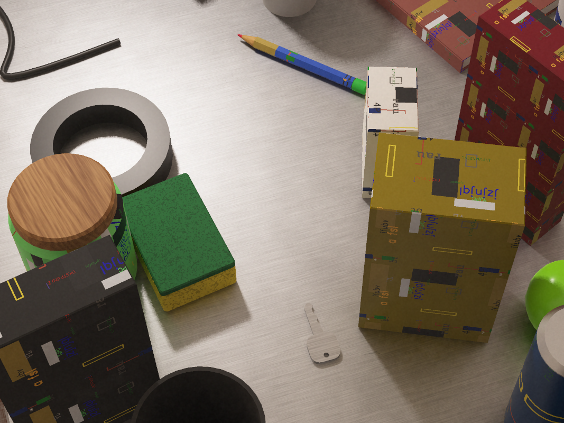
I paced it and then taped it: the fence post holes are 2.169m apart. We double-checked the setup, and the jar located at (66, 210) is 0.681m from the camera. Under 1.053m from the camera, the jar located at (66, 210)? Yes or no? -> yes
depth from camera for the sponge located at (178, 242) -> approx. 0.748m
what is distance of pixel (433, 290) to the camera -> approx. 0.686m
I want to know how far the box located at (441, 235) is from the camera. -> approx. 0.633m
